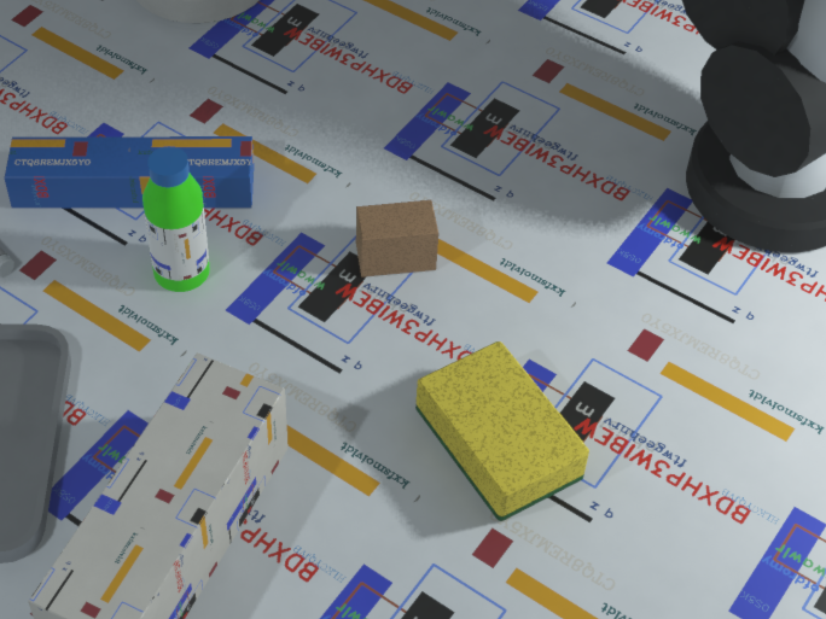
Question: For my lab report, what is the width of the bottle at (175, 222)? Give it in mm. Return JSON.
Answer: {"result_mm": 44}

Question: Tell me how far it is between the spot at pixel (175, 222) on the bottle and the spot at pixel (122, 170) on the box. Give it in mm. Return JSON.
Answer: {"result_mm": 119}

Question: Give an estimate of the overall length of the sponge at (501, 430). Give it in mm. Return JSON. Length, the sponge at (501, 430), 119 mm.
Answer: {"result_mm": 119}

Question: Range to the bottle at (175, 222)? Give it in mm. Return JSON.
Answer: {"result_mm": 1179}

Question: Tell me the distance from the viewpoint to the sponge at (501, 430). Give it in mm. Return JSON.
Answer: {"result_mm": 1105}

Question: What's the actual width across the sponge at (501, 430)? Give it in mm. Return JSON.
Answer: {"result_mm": 81}

